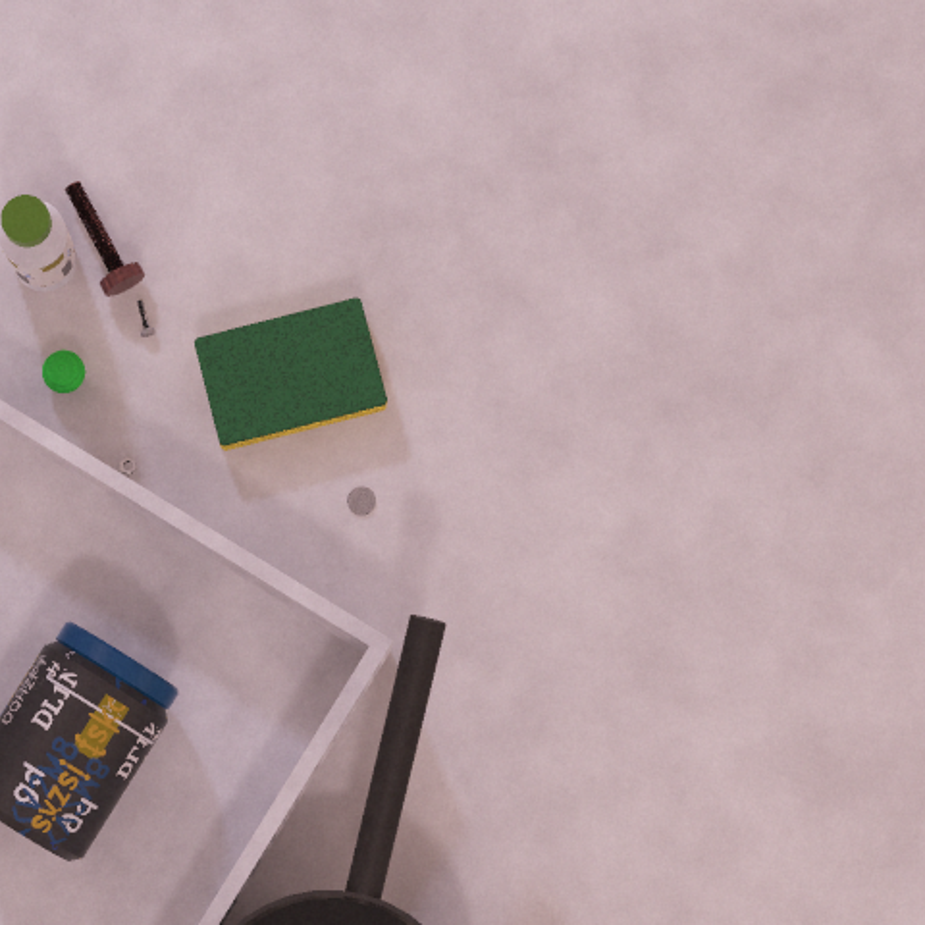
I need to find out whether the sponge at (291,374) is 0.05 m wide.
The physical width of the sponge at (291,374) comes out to 0.07 m.
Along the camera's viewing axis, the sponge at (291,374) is 1.68 m out.
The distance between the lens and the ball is 1.69 m.
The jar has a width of 0.09 m.
